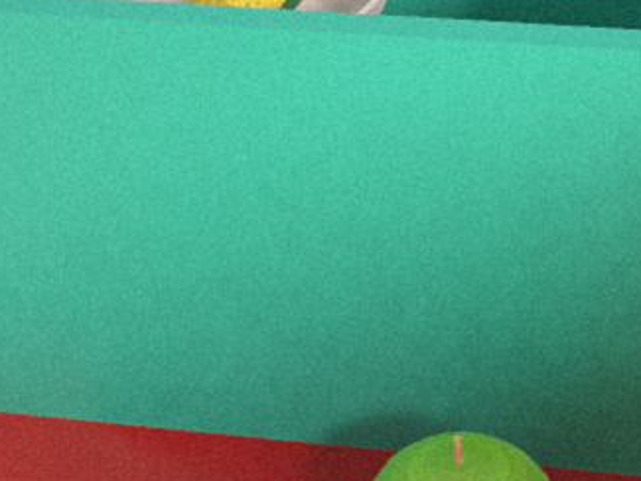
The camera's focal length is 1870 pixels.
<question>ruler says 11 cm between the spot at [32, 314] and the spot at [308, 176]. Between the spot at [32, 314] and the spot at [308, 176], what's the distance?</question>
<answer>11 cm</answer>
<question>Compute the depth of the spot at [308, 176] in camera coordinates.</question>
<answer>53 cm</answer>
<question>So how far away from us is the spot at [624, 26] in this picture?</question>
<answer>76 cm</answer>
